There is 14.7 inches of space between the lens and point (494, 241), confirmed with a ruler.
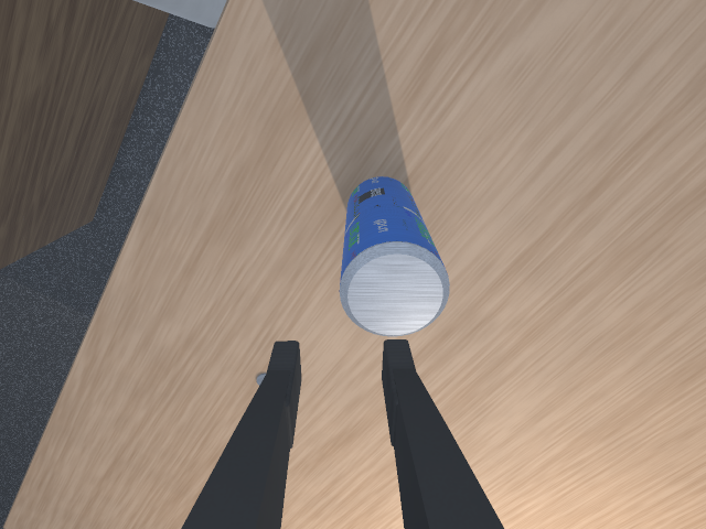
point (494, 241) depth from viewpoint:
14.7 inches
